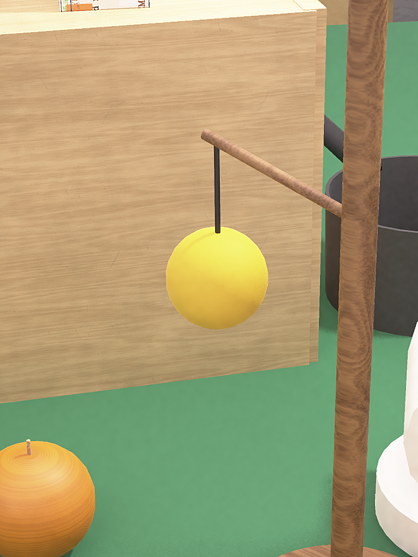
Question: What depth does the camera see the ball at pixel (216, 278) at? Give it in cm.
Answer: Close to 70.4 centimeters.

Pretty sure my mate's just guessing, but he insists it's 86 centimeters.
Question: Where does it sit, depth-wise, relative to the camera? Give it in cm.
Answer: 70.4 centimeters, roughly.

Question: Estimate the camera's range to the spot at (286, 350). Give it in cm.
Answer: Somewhere near 103.8 centimeters.

